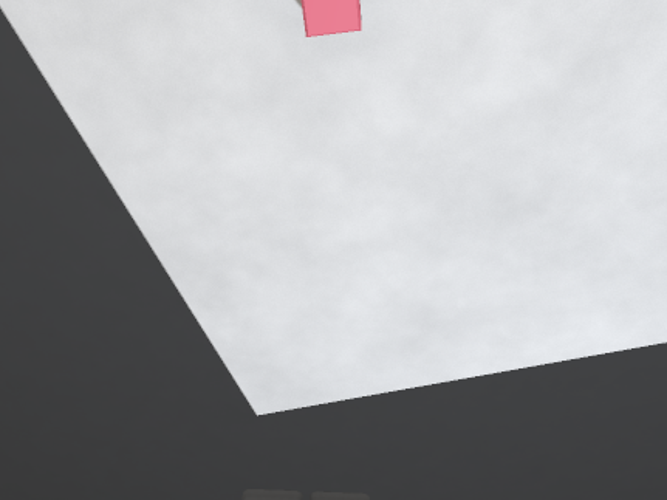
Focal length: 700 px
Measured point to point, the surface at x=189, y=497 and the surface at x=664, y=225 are 2.009 m apart.
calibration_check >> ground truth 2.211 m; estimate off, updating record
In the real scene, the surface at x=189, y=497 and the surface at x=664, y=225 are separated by 2.211 m, point to point.
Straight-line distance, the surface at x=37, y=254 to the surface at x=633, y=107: 1.532 m.
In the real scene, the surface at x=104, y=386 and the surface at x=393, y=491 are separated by 1.014 m, point to point.
